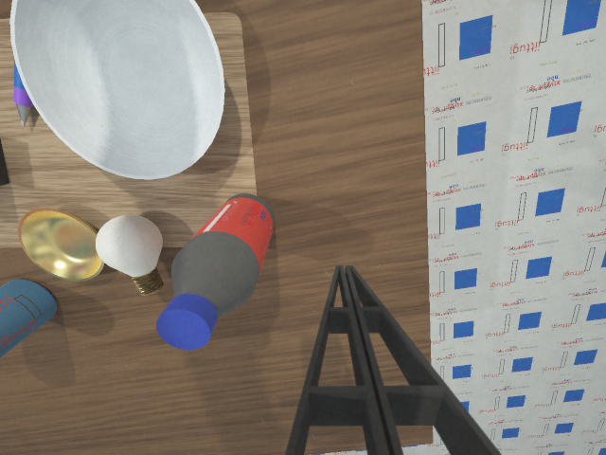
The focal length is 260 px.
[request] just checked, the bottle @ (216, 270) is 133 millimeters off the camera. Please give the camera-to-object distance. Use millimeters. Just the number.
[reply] 133
